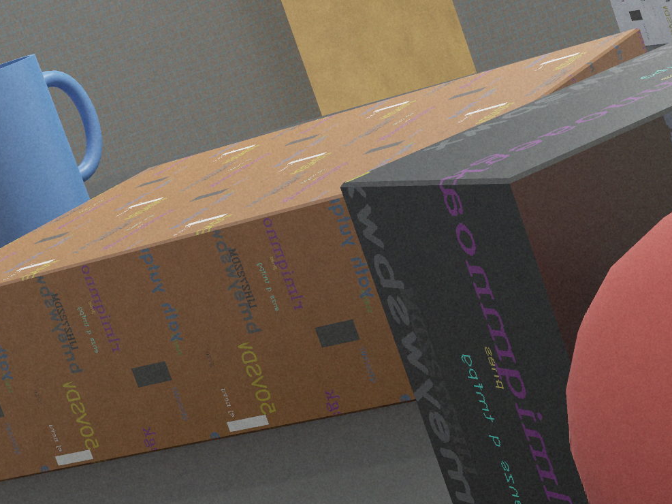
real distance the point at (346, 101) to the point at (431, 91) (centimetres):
204
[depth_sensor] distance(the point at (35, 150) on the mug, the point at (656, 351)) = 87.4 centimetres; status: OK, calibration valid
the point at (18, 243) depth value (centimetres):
67.2
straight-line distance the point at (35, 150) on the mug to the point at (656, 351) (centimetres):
87.4
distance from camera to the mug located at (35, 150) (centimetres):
113.3
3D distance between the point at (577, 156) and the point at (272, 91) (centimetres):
275.5
